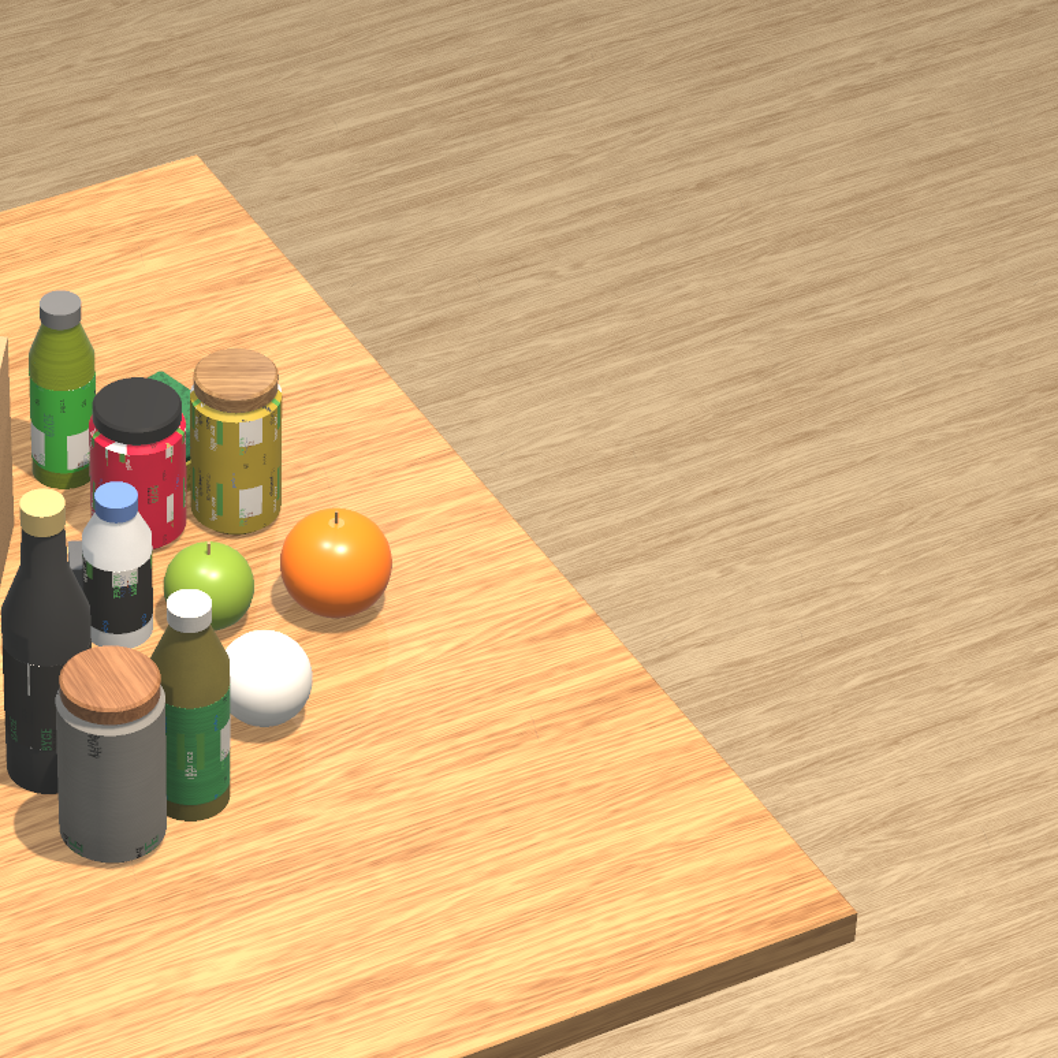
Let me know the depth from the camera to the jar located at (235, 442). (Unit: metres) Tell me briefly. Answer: The depth of the jar located at (235, 442) is 3.67 metres.
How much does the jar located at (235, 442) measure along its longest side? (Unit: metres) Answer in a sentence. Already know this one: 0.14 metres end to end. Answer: The span of the jar located at (235, 442) along its longest direction is 0.14 metres.
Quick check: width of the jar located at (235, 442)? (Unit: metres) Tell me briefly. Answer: Width-wise, the jar located at (235, 442) comes in at 0.07 metres.
